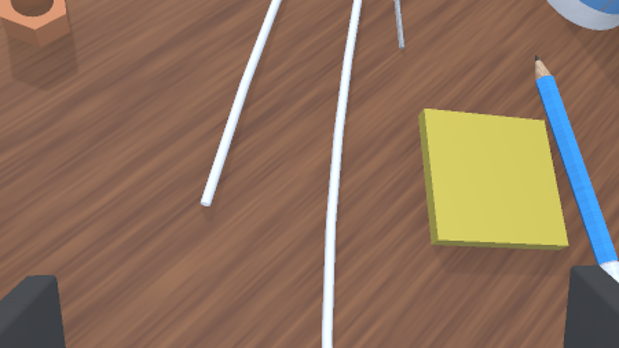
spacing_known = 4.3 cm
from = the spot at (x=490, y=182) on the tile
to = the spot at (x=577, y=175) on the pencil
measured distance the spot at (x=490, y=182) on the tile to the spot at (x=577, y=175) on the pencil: 4.3 cm.
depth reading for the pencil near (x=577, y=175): 26.1 cm.
